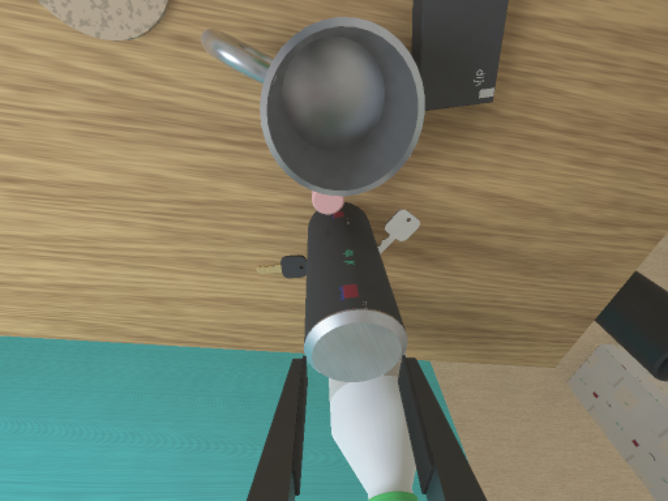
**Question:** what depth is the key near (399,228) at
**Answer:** Approx. 26.7 centimetres.

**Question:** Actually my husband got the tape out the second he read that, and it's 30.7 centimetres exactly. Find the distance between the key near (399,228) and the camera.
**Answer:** 30.7 centimetres.

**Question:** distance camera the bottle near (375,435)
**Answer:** Approx. 21.2 centimetres.

